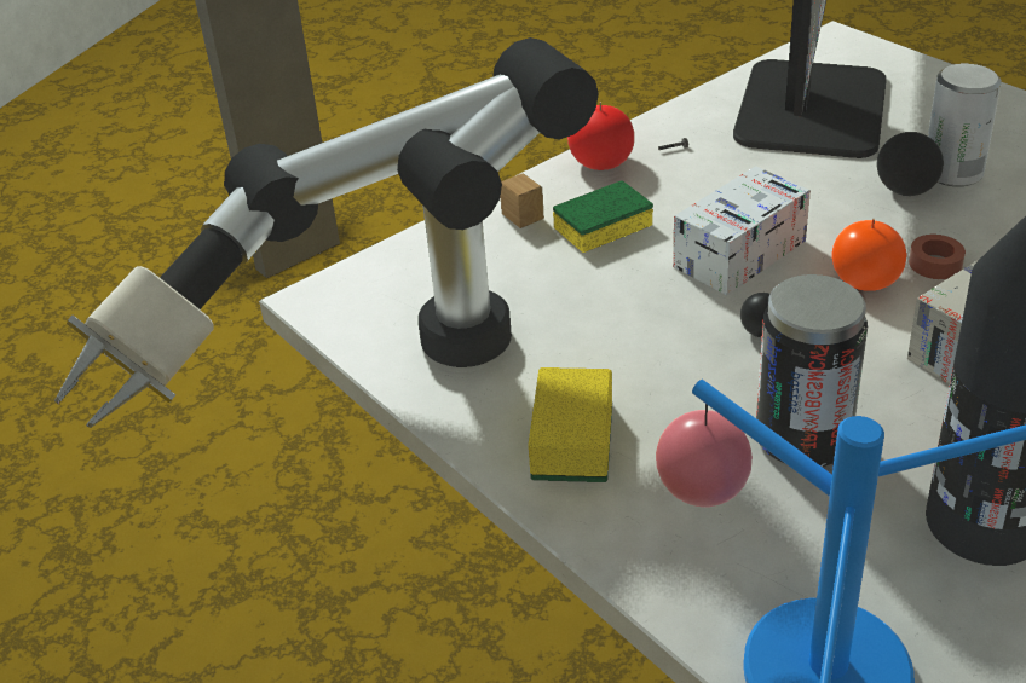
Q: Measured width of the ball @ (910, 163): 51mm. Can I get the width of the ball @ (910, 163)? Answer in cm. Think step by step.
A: True size ≈ 5.1 cm (your figure)
So the width is 5.1 cm.
